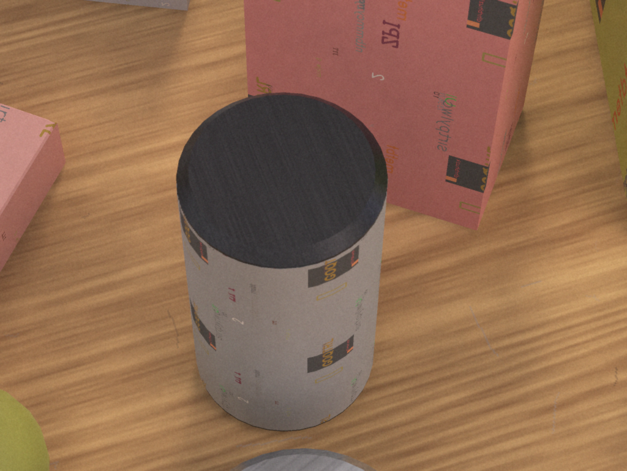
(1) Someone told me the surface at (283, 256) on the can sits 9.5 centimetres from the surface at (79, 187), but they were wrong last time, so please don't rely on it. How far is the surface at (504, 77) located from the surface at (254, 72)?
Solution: approximately 10 centimetres
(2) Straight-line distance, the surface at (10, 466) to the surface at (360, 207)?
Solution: approximately 14.5 centimetres
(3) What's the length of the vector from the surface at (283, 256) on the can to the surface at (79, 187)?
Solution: approximately 18.1 centimetres
